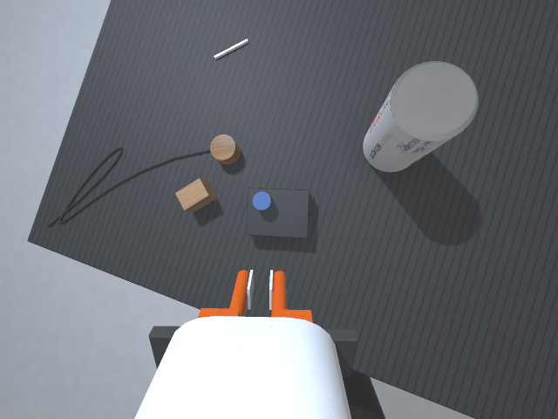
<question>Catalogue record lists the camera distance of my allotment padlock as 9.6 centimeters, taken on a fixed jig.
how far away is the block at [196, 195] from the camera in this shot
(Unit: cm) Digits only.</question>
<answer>31.8</answer>
